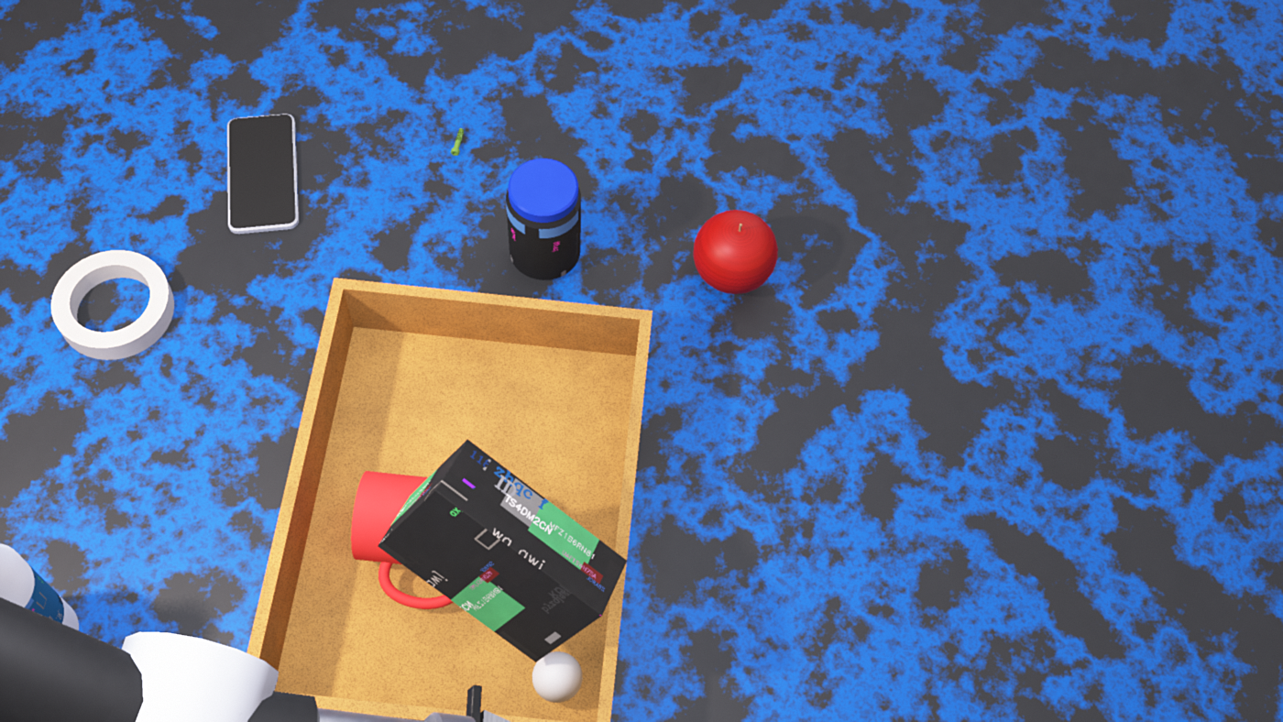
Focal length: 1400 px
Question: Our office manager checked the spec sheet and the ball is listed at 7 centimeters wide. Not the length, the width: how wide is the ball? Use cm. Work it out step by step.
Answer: True size ≈ 7.0 cm (as stated)
No estimate is needed, so the answer is 7.0 cm.
